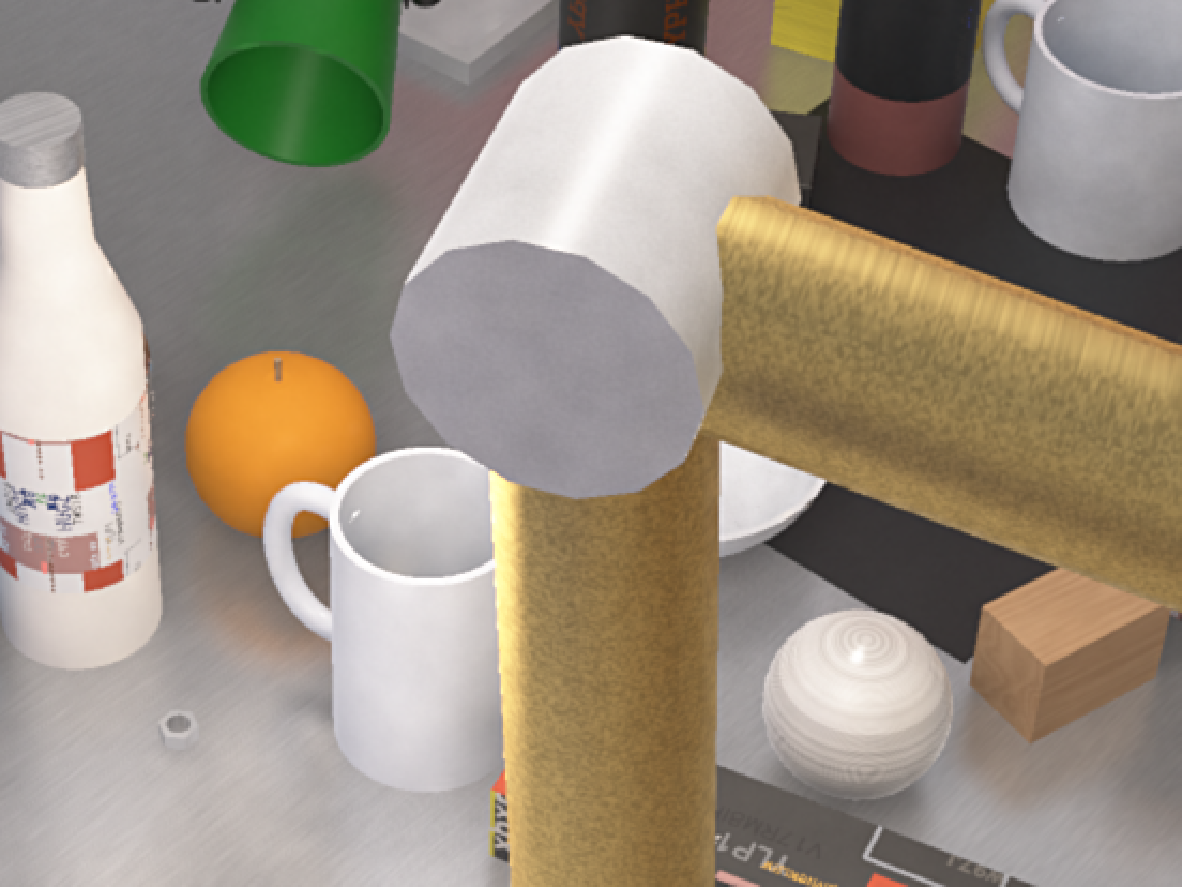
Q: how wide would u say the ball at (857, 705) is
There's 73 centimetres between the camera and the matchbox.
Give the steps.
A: Distance ≈ 111.4 cm
Edge pixels: (763, 704), (951, 704)
Size in pixels = 951 − 763 = 188 px
Focal length ≈ 3200 px
Actual size = distance × size in pixels / focal length = 111.4 × 188 / 3200 = 6.5 cm
